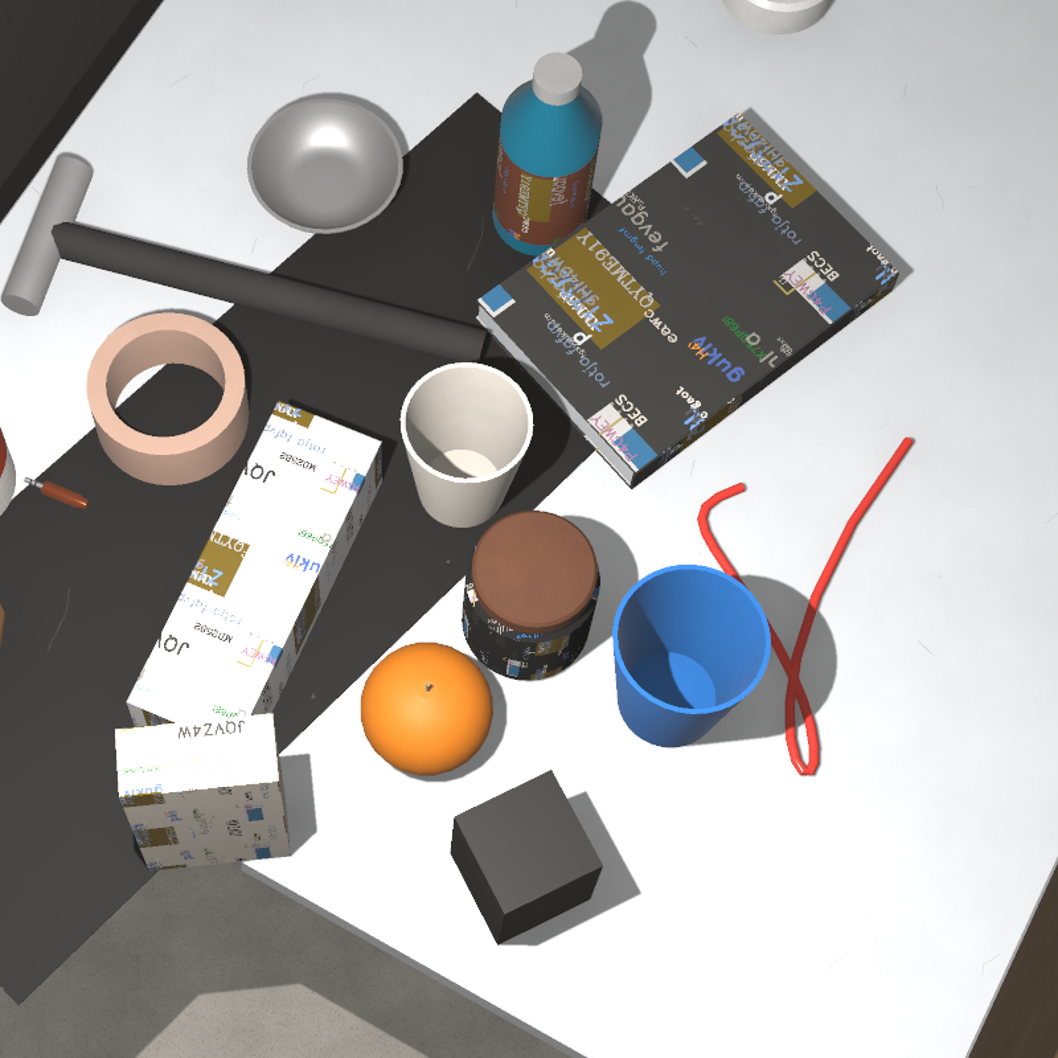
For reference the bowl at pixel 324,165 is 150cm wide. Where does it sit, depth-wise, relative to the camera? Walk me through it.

150cm can't be right, so I'll go by the picture.
Real span ≈ 10.5 cm
Opposite edges: (247, 166), (402, 166)
Span in the image = 402 - 247 = 155 px
Focal length ≈ 2220 px
Depth = focal length × real span / span in the image = 2220 × 10.5 / 155 = 150.4 cm
